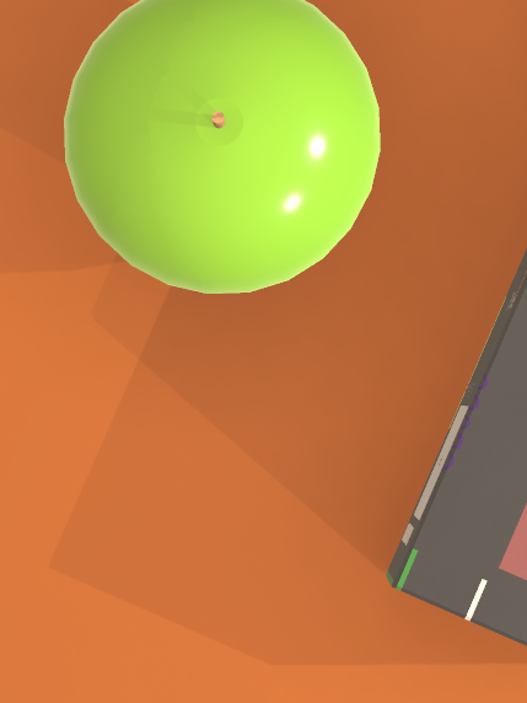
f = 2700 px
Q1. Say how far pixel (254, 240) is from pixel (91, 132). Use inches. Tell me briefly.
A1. Close to 1.6 in.

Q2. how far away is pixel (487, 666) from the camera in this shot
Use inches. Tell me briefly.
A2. 23.8 in, roughly.

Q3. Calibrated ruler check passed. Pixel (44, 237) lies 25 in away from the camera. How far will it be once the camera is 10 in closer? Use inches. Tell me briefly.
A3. It works out to 15 in.

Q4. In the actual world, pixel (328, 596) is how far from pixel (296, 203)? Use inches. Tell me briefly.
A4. I get 4.2 in.

